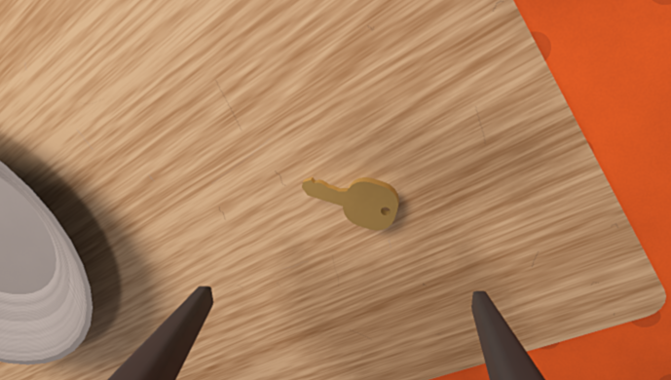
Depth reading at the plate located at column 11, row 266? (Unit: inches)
~10.5 in.
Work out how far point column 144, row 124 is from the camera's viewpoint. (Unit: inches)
~8 in.
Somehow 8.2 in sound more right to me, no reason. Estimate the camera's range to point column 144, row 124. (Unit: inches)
~8 in.
